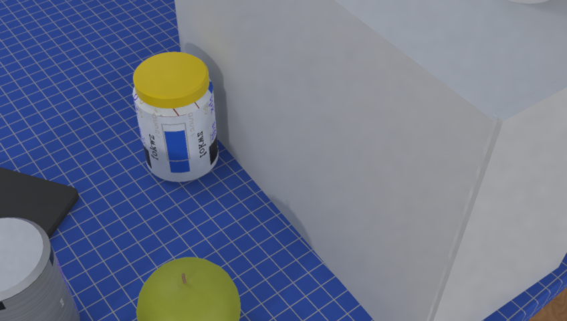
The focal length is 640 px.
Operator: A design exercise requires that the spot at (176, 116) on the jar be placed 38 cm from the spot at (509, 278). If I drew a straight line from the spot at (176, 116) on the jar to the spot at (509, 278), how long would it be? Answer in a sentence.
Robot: A string stretched from the spot at (176, 116) on the jar to the spot at (509, 278) would measure 31.4 cm.
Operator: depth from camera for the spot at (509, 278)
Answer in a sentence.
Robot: Seen from the camera, the spot at (509, 278) lies at a depth of 51.1 cm.
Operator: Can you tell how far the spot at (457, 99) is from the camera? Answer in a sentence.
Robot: The spot at (457, 99) sits 34.2 cm from the camera.
